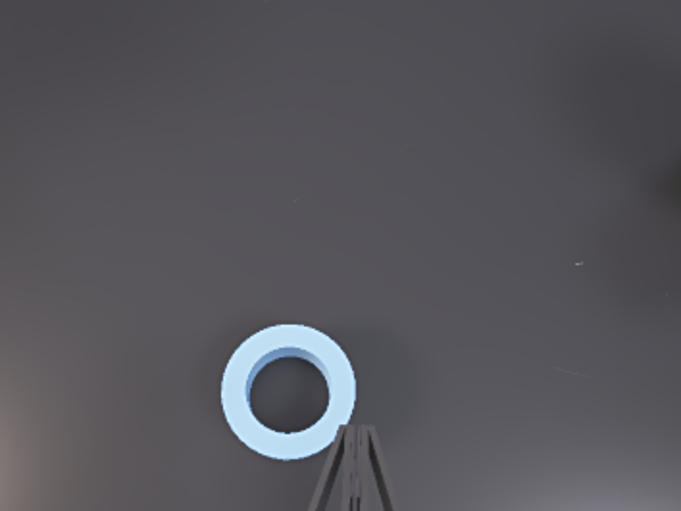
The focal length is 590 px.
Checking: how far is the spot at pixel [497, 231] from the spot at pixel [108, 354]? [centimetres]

17.3 cm

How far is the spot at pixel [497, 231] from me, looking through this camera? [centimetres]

26.6 cm

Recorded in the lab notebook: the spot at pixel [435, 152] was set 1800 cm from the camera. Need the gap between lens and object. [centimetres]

Roughly 27.8 cm. The 1800 cm figure must have the wrong number or unit.

